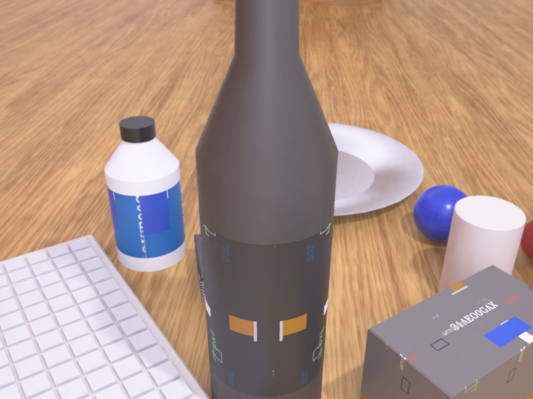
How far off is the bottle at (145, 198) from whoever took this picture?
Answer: Around 0.474 meters.
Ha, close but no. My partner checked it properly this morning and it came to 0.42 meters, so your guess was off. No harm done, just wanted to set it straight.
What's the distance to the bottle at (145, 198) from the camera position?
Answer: 0.42 meters.
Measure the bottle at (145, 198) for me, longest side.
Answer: Around 0.125 meters.
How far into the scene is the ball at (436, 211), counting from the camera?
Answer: Around 0.463 meters.
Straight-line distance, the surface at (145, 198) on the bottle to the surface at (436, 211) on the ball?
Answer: Around 0.238 meters.
